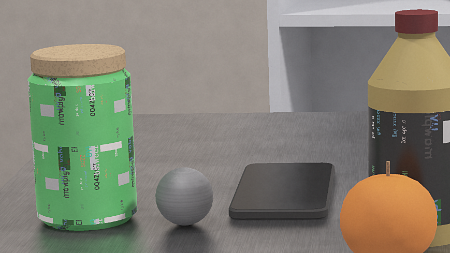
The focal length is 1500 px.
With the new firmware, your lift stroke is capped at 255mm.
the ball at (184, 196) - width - 44mm
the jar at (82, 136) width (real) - 76mm
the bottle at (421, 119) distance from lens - 1041mm
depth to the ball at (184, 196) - 1120mm
